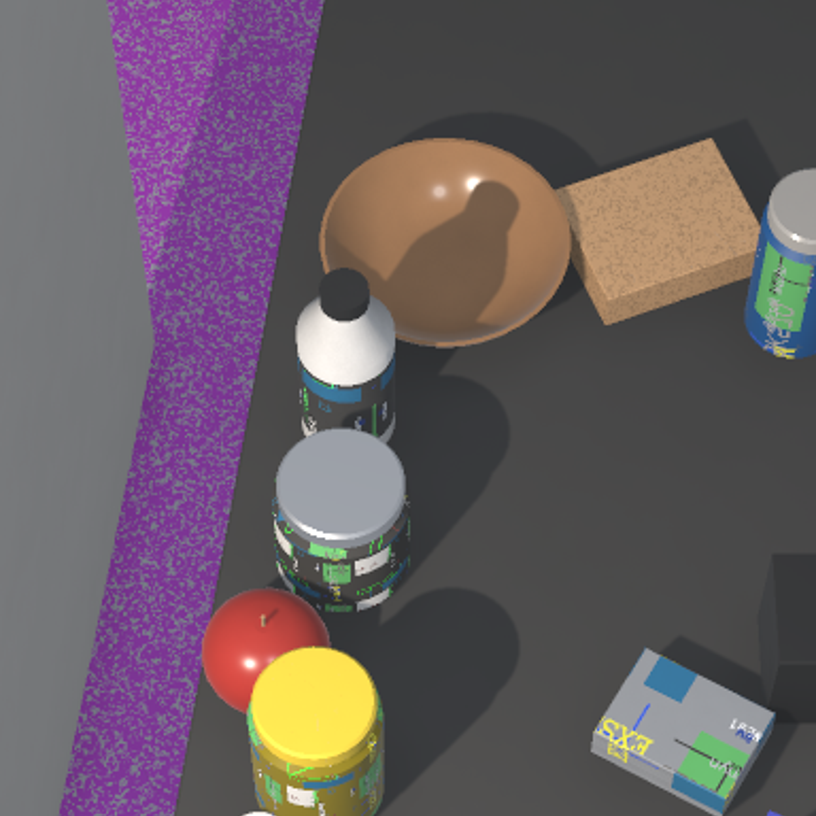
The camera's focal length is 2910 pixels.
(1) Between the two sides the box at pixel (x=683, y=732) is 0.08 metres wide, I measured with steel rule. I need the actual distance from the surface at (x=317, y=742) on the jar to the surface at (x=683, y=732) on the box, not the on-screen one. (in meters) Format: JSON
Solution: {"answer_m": 0.21}
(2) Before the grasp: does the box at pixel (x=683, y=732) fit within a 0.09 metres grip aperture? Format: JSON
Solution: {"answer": true}
